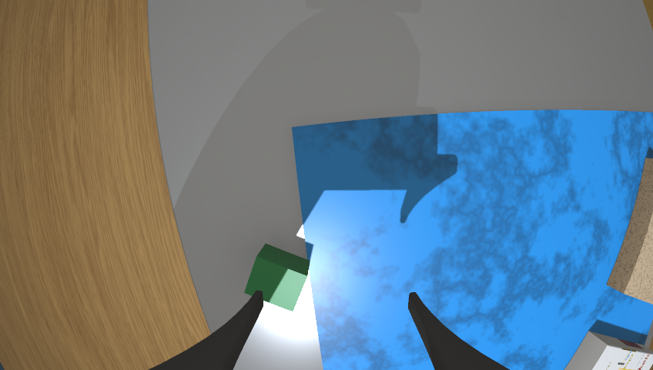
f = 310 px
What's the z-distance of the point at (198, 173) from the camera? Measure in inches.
approx. 7.7 inches
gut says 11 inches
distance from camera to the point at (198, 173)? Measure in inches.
approx. 7.7 inches
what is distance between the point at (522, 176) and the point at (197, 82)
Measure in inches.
approx. 9.3 inches
